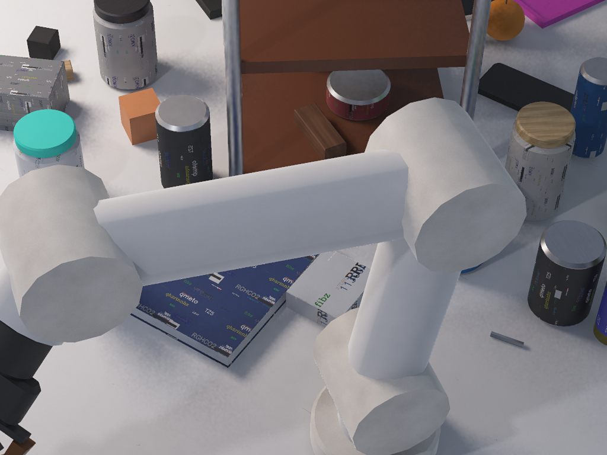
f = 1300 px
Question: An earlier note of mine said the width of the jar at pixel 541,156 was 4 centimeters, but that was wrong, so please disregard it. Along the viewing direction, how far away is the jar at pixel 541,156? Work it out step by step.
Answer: Physical span ≈ 7.4 cm
Opposite edges: (507, 155), (568, 167)
Apparent span = √((568 − 507)² + (167 − 155)²) = 62 px
Depth = focal length × physical span / apparent span = 1300 × 7.4 / 62 = 155.2 cm
